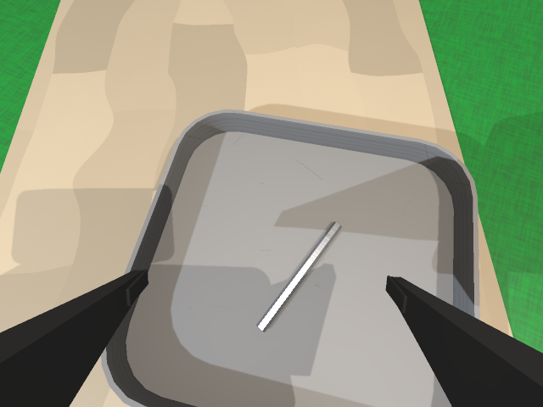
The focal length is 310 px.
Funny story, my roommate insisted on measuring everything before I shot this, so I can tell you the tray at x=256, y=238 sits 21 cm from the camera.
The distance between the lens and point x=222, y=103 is 25.8 cm.
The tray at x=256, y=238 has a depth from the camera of 21 cm.
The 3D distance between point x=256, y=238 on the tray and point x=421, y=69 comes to 20.1 cm.
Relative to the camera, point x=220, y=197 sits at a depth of 22.2 cm.
